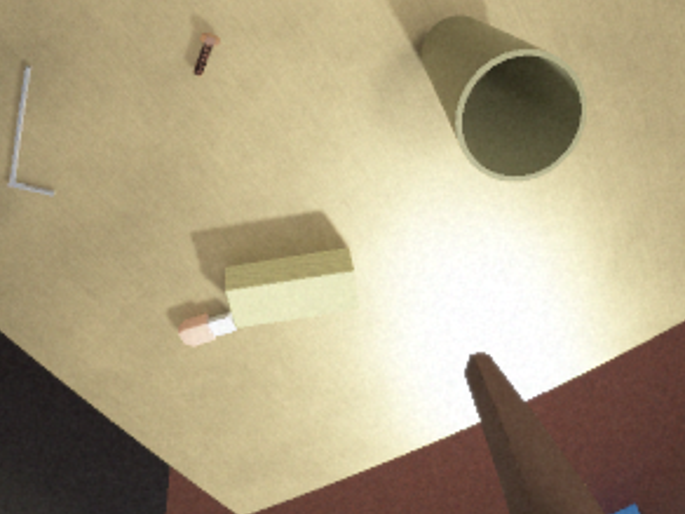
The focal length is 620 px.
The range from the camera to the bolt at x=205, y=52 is 330 millimetres.
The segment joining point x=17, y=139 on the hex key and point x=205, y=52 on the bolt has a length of 130 millimetres.
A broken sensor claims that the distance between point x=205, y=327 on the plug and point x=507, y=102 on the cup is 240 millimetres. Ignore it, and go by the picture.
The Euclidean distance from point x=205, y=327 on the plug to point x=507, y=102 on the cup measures 258 millimetres.
